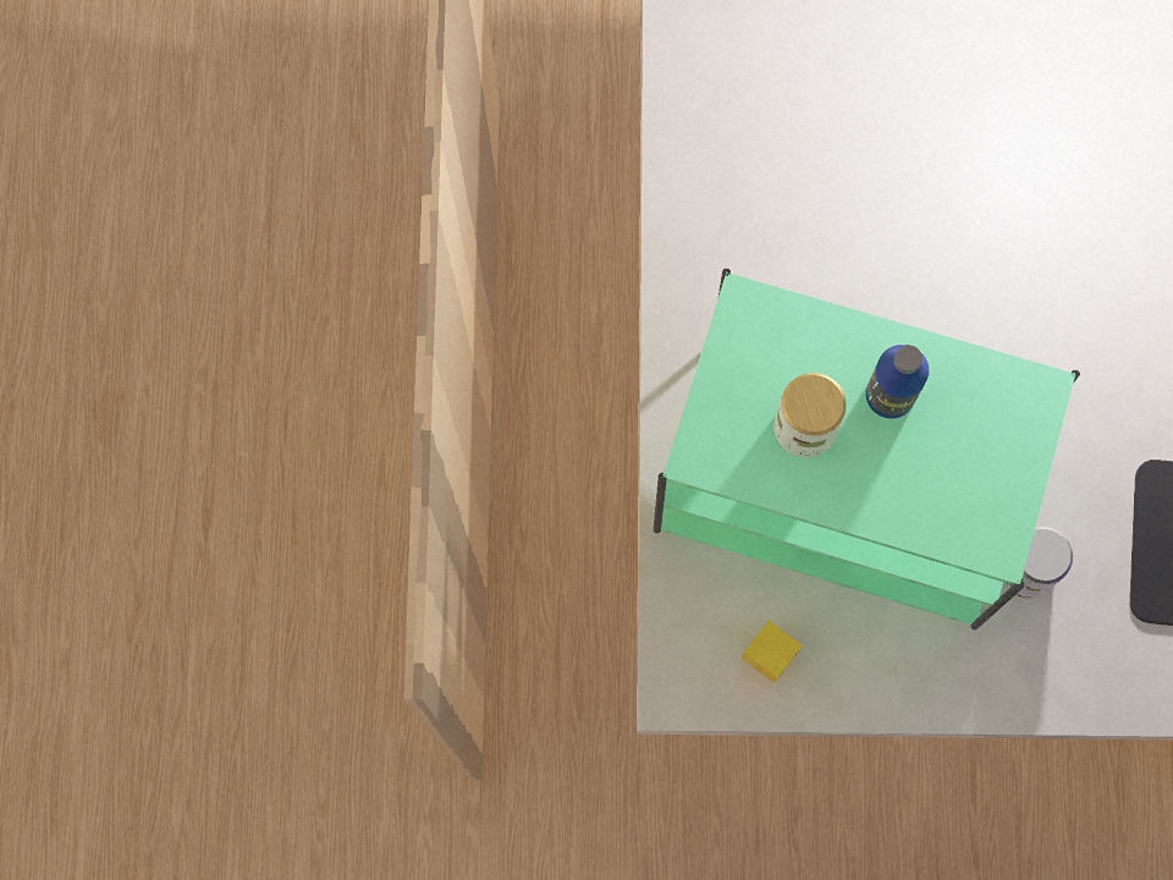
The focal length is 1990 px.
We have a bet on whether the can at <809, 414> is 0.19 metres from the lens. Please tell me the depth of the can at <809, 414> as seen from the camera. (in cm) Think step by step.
Real size ≈ 7.0 cm
Opposite edges: (780, 405), (839, 425)
Size in pixels = √((839 - 780)² + (425 - 405)²) = 62 px
Depth = focal length × real size / size in pixels = 1990 × 7.0 / 62 = 224.7 cm
